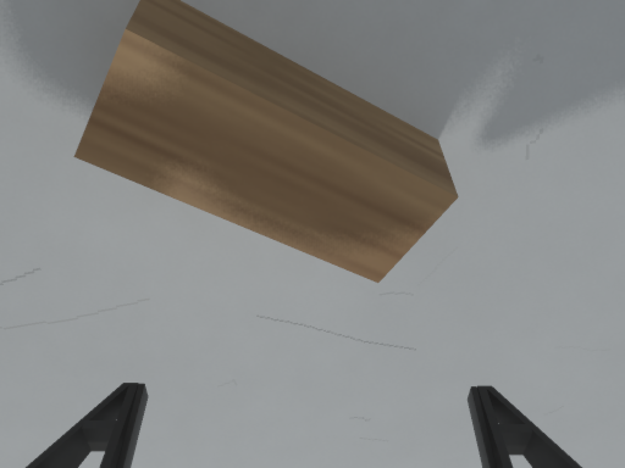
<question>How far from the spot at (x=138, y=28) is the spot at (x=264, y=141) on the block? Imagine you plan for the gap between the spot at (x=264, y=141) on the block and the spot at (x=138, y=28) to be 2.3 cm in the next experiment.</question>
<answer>3 cm</answer>
